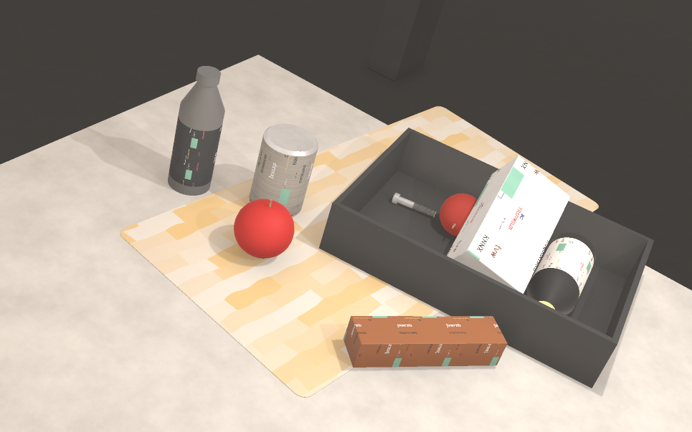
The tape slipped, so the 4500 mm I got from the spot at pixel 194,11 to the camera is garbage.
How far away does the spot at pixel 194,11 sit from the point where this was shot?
3357 mm

